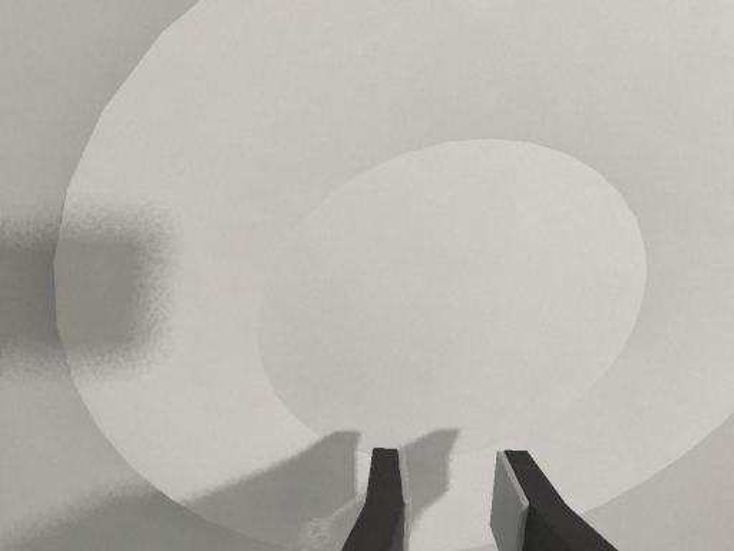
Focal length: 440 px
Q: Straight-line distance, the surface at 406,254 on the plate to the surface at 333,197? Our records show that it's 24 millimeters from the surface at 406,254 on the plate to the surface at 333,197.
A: 24 millimeters
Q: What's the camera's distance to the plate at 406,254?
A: around 112 millimeters
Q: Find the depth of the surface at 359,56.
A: around 80 millimeters
